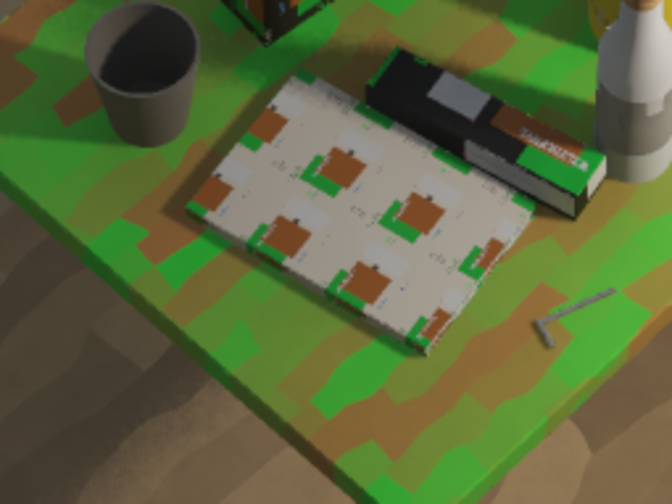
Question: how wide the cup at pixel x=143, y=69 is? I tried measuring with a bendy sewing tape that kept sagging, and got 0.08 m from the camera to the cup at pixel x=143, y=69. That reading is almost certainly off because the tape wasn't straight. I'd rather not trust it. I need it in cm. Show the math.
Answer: Distance ≈ 339.0 cm
Endpoints: (90, 73), (196, 73)
Span in the image = 196 - 90 = 106 px
Focal length ≈ 4510 px
True span = distance × span in the image / focal length = 339.0 × 106 / 4510 = 8.0 cm
